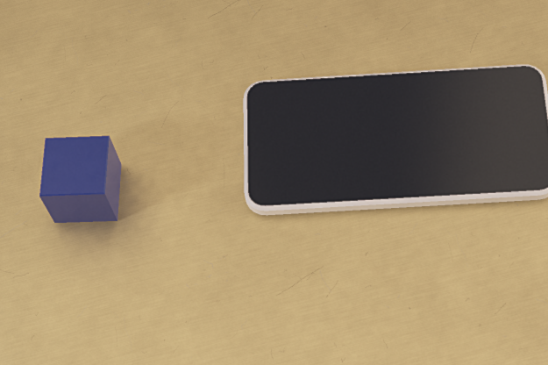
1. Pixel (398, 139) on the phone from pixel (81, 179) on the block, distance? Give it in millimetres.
About 158 millimetres.
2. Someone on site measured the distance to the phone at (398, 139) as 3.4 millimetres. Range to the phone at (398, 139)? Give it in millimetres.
3.4 millimetres can't be right. It looks like about 647 millimetres.
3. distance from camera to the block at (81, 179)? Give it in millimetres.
About 626 millimetres.
